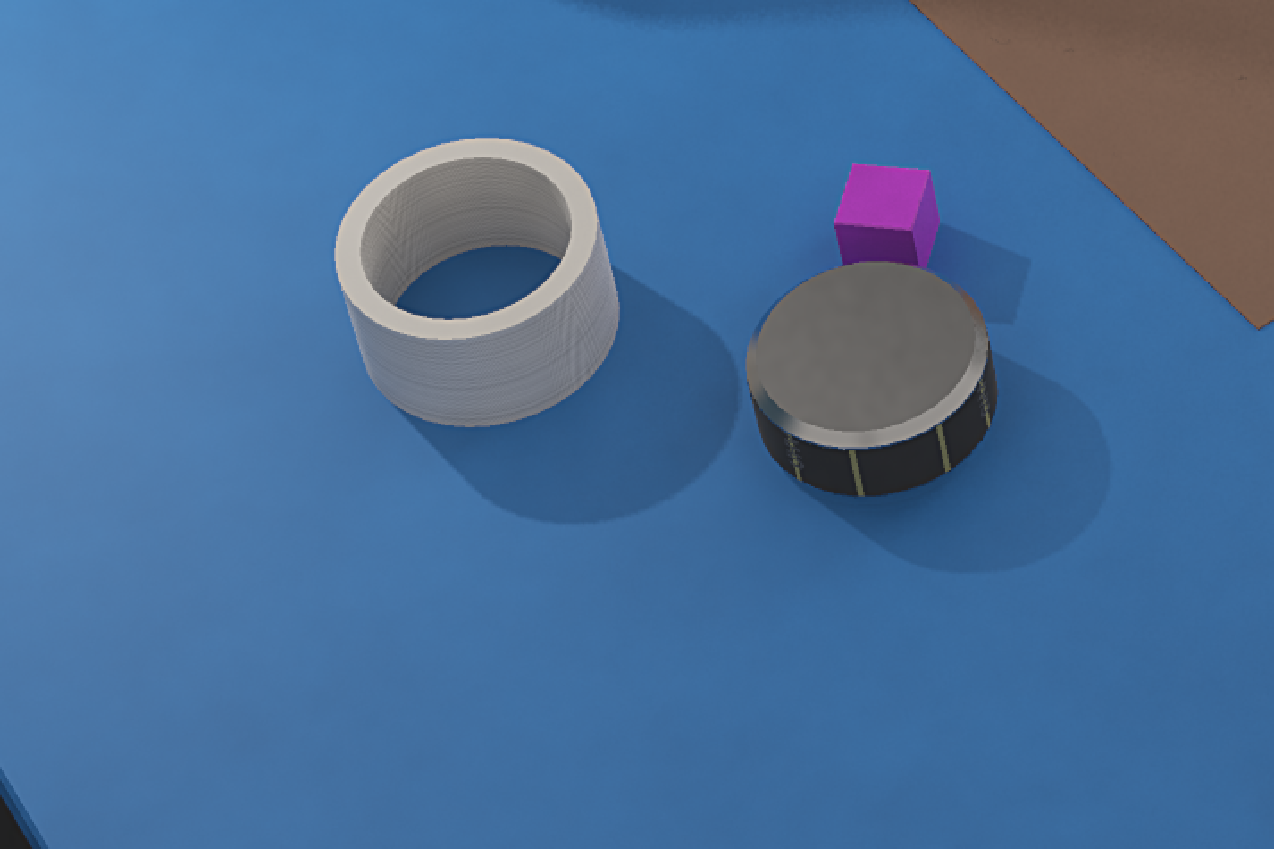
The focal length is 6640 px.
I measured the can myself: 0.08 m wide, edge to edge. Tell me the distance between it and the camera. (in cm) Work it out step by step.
Physical size ~ 8.0 cm (given)
Edge pixels: (753, 402), (990, 355)
Apparent size = sqrt((990 - 753)**2 + (402 - 355)**2) = 242 px
Distance = focal length * physical size / apparent size = 6640 * 8.0 / 242 = 219.5 cm
